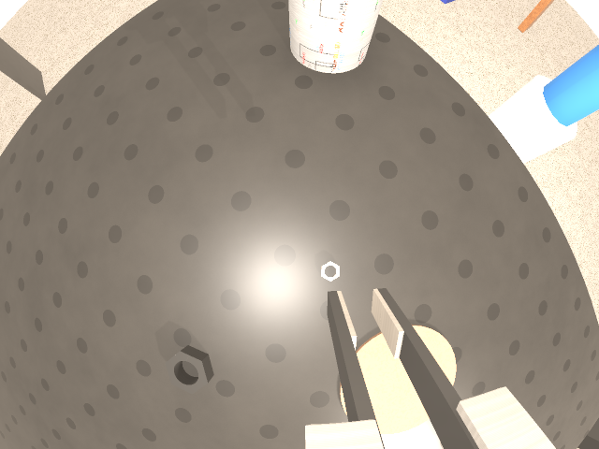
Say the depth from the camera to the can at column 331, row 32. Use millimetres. 171 mm
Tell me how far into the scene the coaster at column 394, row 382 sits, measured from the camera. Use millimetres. 188 mm
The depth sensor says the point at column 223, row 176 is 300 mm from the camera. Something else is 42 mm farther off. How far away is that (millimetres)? 342 mm
